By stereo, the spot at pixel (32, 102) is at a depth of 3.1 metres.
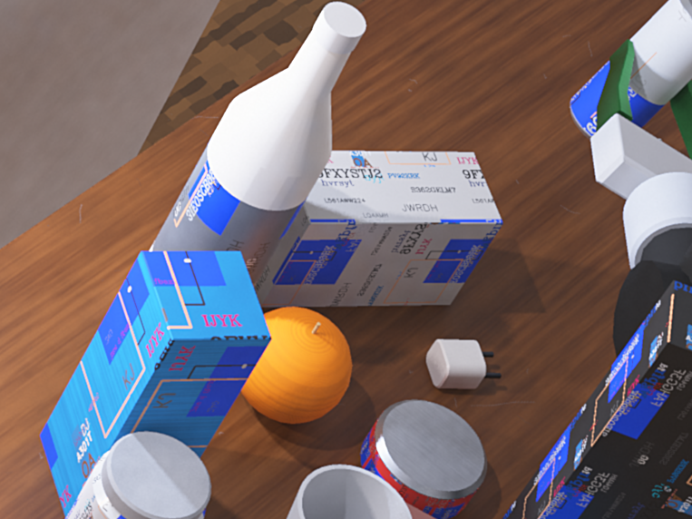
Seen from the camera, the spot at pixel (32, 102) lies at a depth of 3.1 metres.
